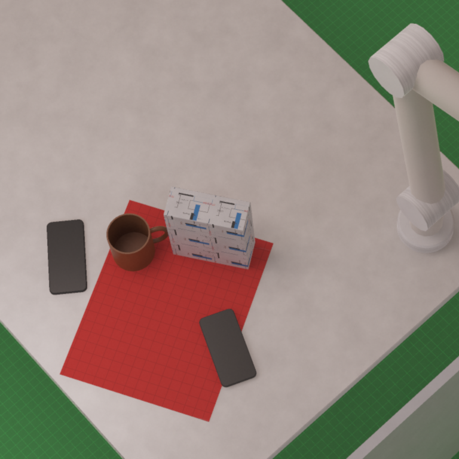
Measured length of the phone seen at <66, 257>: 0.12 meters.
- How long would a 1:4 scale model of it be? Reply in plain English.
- It works out to 0.03 meters.
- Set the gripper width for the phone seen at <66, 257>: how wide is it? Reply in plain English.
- 0.06 meters wide.
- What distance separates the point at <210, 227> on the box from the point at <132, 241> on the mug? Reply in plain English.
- I get 0.2 meters.
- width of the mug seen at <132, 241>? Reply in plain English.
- 0.09 meters wide.
